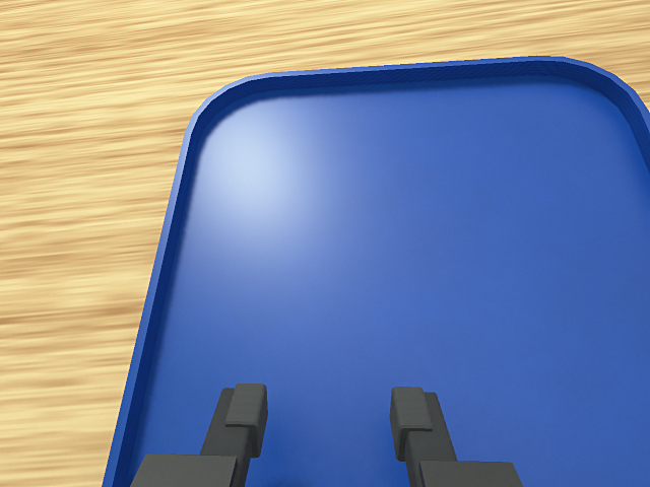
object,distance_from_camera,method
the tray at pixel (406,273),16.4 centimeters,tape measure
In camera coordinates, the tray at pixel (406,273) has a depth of 16.4 centimeters.
